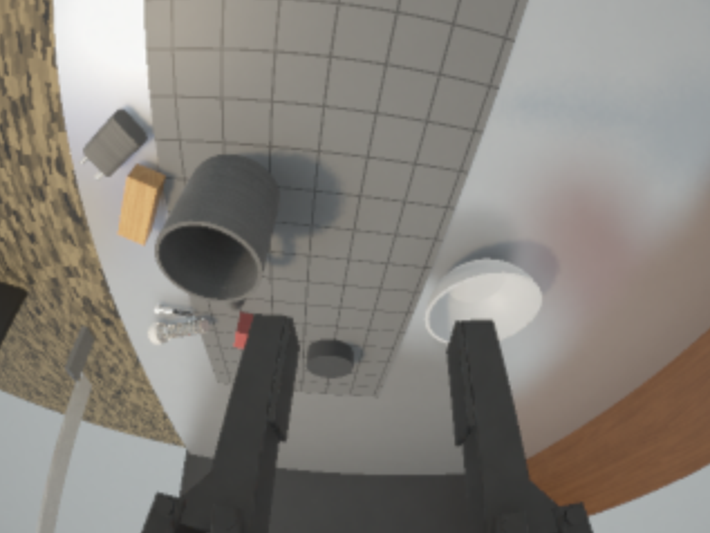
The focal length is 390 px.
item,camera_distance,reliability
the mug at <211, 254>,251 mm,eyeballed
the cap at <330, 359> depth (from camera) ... 420 mm
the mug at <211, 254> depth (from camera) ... 286 mm
